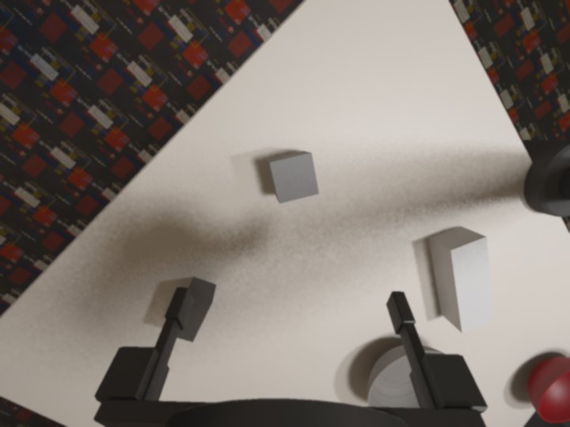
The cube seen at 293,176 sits 22.4 cm from the camera.
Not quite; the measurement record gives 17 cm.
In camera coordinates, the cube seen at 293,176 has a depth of 17 cm.
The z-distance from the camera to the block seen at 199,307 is 19.3 cm.
